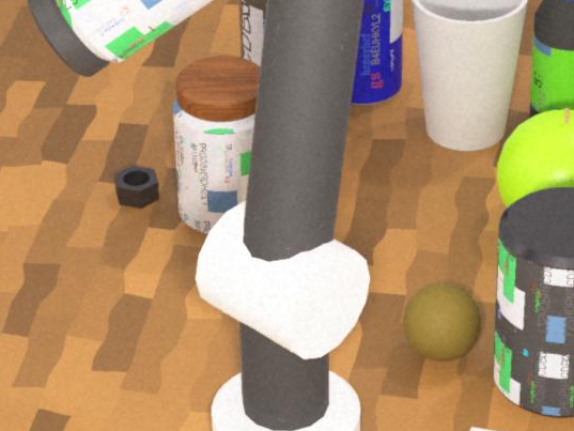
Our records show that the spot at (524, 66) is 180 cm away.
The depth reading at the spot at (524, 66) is 180 cm.
